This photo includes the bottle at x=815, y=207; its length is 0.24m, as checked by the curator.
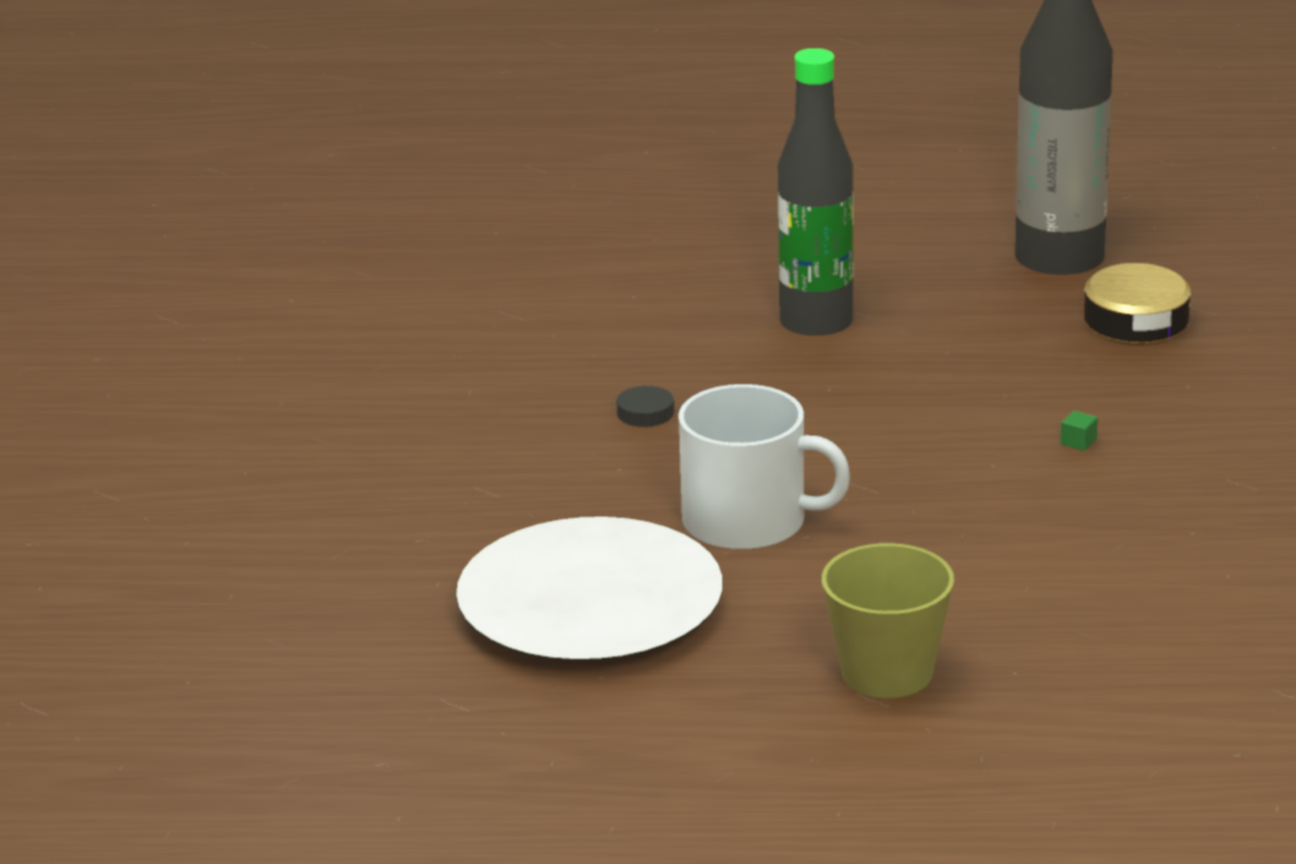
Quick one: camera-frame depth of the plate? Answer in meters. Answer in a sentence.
The plate sits 2.44m from the camera.
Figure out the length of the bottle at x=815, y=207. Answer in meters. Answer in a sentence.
Along its longest axis, the bottle at x=815, y=207 measures 0.24m.
